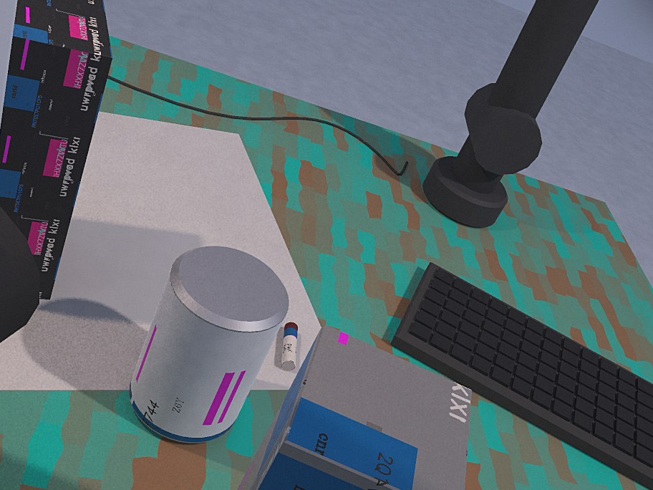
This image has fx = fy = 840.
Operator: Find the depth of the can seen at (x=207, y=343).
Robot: About 48.2cm.
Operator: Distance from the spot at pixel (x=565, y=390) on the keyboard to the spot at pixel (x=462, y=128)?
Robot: About 285.3cm.
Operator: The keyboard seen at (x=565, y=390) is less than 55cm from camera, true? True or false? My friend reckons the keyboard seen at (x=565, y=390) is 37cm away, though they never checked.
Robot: False.
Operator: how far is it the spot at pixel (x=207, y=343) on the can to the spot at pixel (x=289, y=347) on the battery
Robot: About 15.4cm.
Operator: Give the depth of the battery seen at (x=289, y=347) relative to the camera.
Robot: About 62.9cm.
